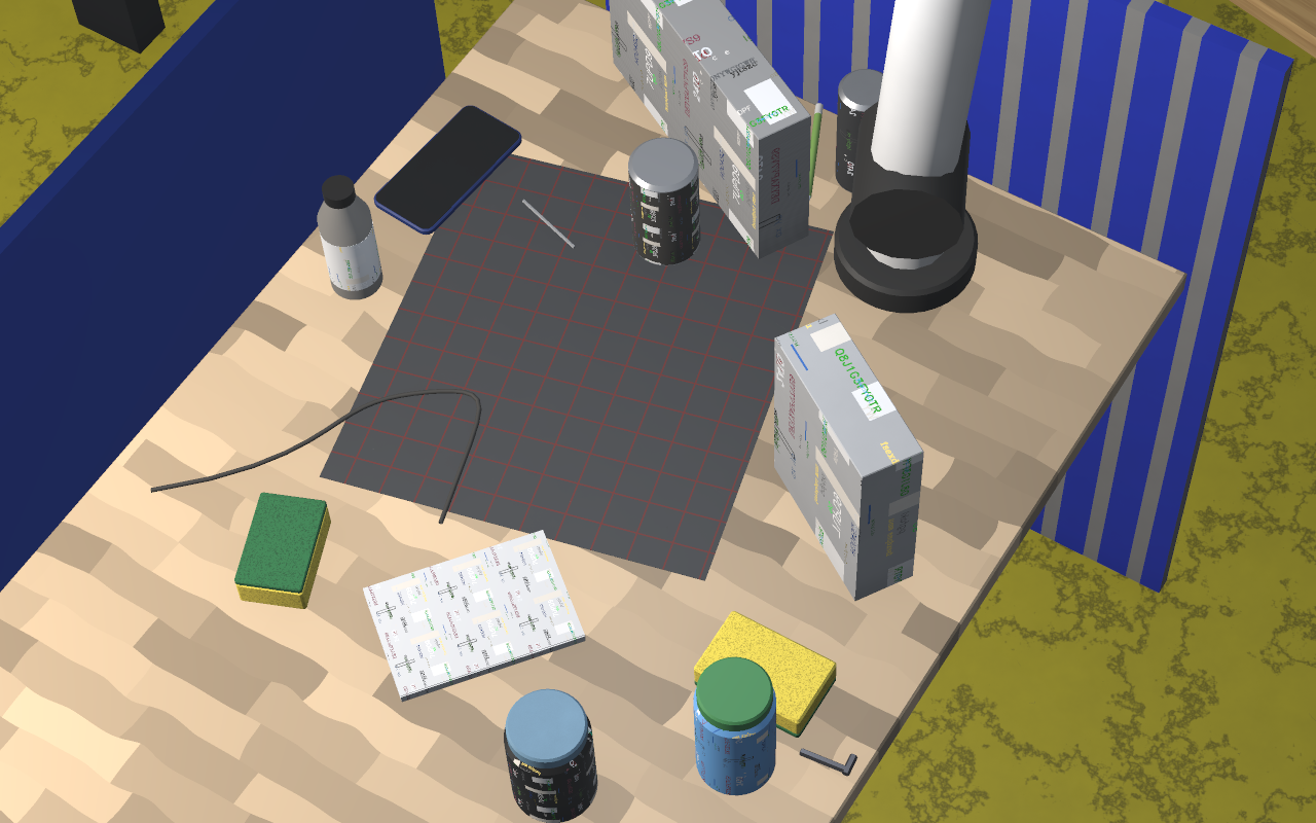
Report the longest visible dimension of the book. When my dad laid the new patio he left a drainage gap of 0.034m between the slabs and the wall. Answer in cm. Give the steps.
Distance from the camera ~ 240.4 cm
Endpoints: (383, 644), (564, 584)
Apparent size = sqrt((564 - 383)**2 + (644 - 584)**2) = 191 px
Focal length ~ 2710 px
Physical size = distance from the camera * apparent size / focal length = 240.4 * 191 / 2710 = 16.9 cm
